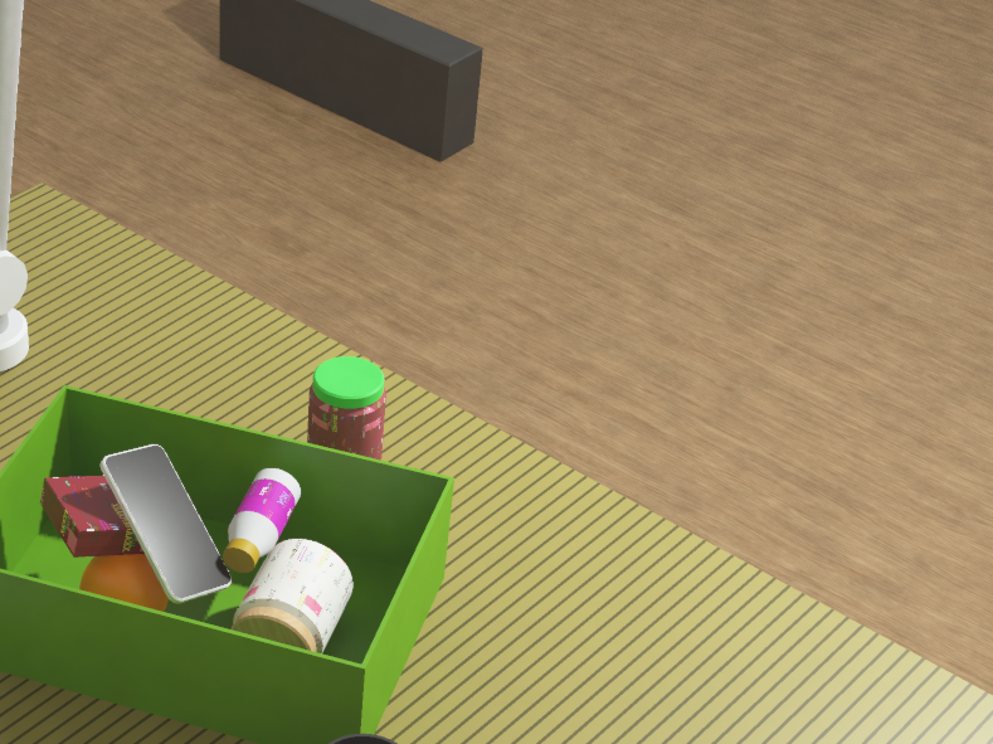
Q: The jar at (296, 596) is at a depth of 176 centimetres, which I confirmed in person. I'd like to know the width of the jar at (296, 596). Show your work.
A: Distance = 176.0 cm, as given
Opposite edges: (256, 576), (338, 617)
Size in pixels = √((338 − 256)² + (617 − 576)²) = 92 px
Focal length ≈ 2030 px
Real size = distance × size in pixels ÷ focal length = 176.0 × 92 ÷ 2030 = 8.0 cm
